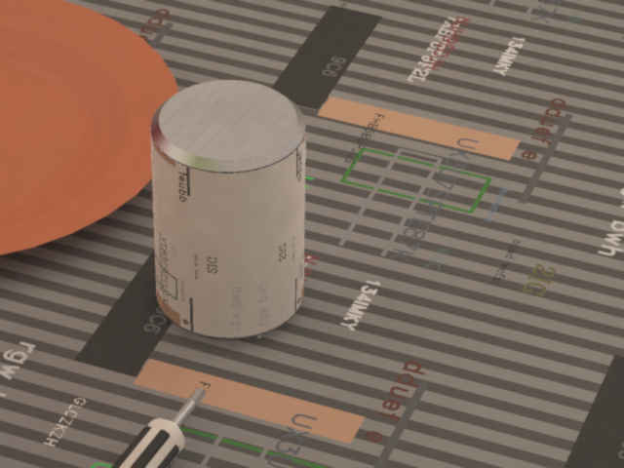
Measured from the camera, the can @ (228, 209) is 1.139m away.
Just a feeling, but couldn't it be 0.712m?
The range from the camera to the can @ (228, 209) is 1.139m.
